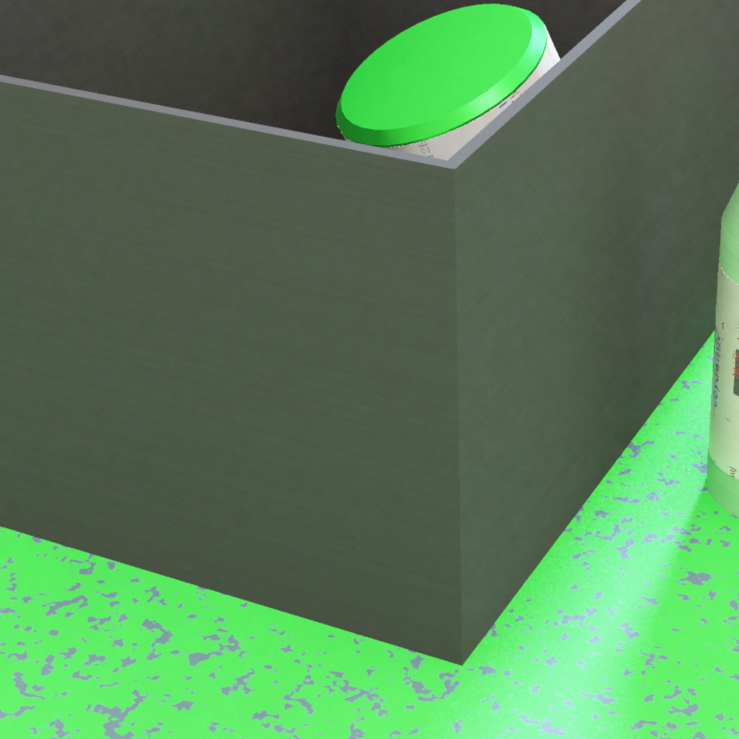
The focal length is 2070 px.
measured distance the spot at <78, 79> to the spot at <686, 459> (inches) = 10
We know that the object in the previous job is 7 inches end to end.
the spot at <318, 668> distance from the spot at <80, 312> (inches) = 5
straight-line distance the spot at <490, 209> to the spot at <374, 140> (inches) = 7
